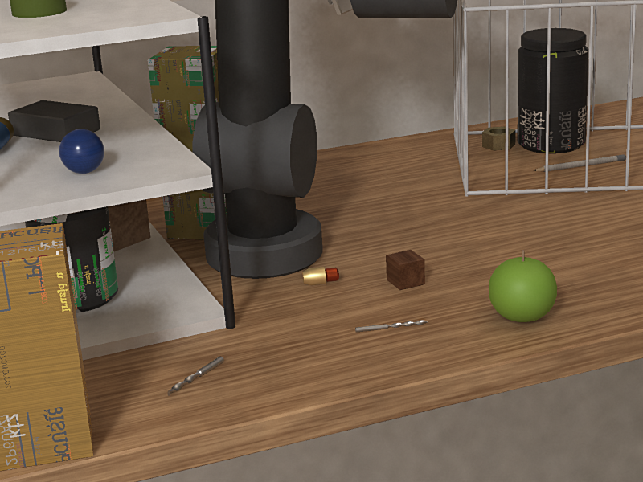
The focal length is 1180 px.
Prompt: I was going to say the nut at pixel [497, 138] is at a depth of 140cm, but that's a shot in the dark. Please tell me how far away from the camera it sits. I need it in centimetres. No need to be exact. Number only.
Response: 154

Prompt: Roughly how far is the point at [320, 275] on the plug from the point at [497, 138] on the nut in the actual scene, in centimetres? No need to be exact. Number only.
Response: 47

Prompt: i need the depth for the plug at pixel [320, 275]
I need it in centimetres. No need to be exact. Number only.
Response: 116

